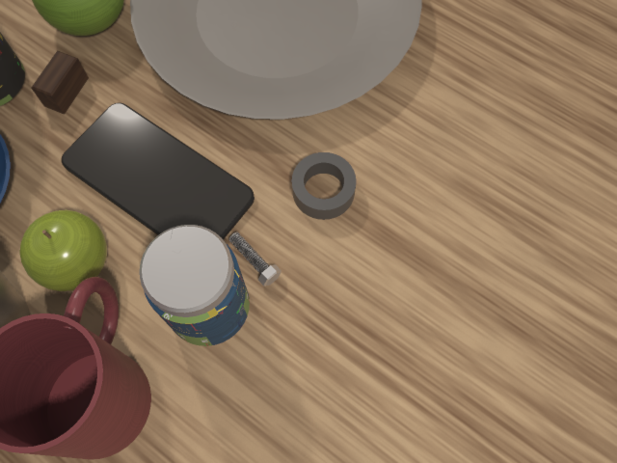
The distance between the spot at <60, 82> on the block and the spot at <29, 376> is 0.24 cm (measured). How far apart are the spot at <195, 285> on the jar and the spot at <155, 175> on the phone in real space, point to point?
around 0.158 meters

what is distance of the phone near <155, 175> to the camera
around 0.503 meters

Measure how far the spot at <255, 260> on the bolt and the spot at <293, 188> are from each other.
around 0.064 meters

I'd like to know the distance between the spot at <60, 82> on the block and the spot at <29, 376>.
0.24 cm can't be right. It looks like about 0.243 meters.

